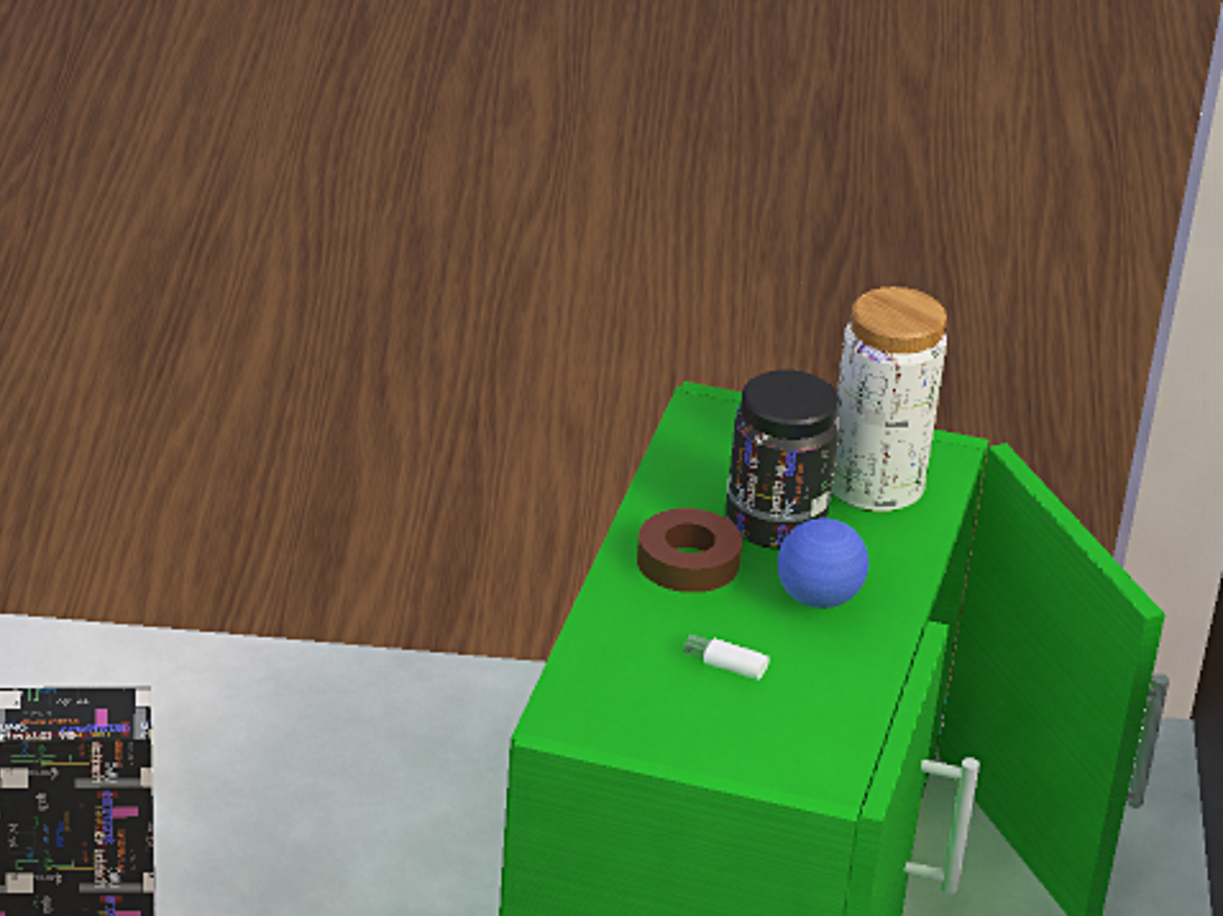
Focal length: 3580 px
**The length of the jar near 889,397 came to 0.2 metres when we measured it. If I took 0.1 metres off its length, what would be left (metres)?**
0.1 metres

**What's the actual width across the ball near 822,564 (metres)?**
0.08 metres

